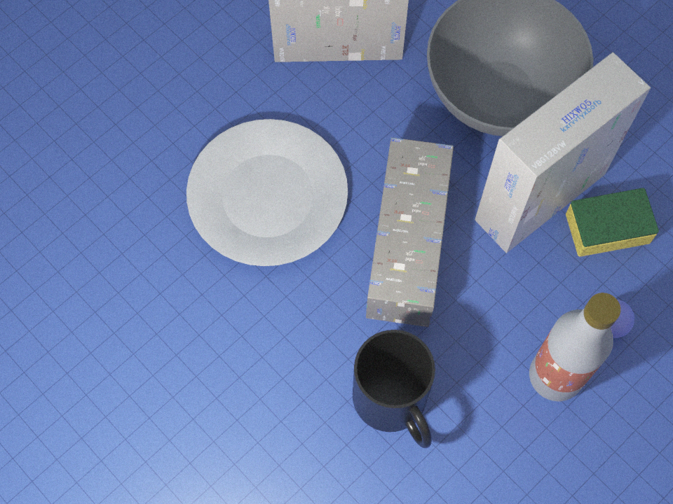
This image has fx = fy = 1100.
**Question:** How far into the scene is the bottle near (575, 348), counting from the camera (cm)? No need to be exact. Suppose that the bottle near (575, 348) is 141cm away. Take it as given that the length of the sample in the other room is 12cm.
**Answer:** 141cm

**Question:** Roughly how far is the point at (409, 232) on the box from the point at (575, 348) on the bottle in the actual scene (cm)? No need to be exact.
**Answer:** about 31cm

